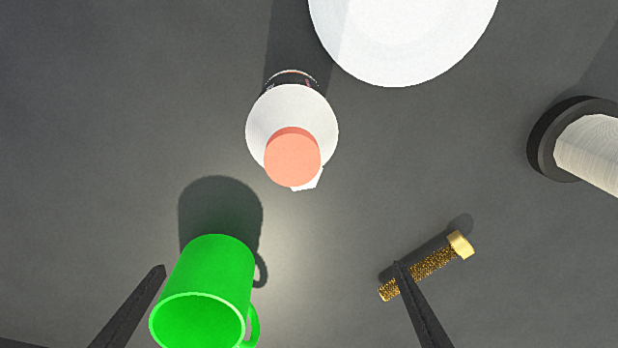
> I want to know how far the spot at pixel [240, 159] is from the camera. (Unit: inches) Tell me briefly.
12.6 inches.
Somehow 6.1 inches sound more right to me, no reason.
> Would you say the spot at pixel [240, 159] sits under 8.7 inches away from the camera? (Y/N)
N
